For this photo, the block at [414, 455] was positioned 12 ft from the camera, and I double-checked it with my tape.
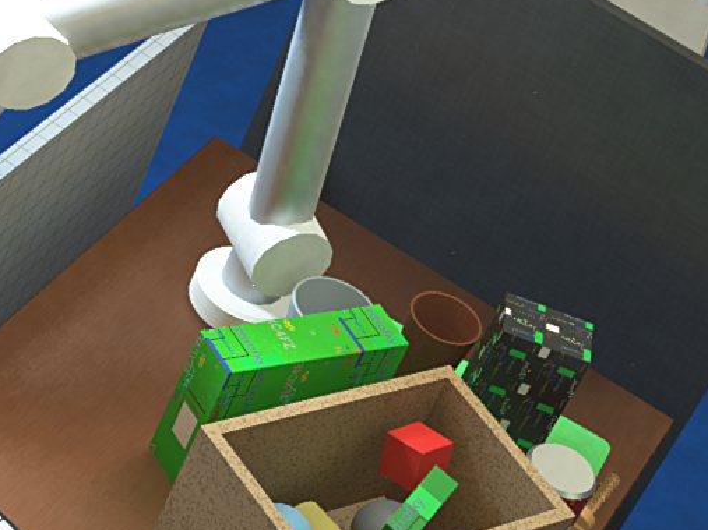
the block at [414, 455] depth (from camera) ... 12 ft
